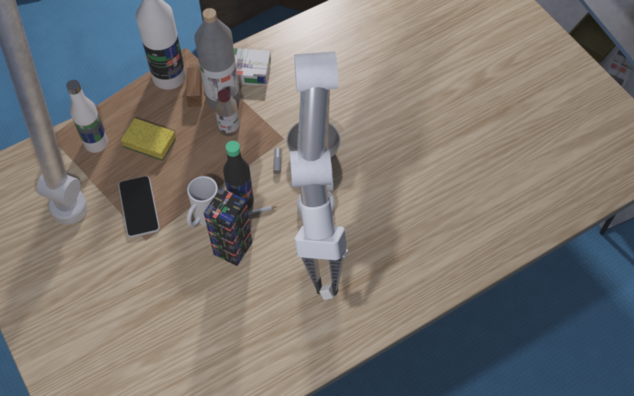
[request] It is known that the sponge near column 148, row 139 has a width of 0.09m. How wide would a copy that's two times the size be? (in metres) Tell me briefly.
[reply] It works out to 0.18m.
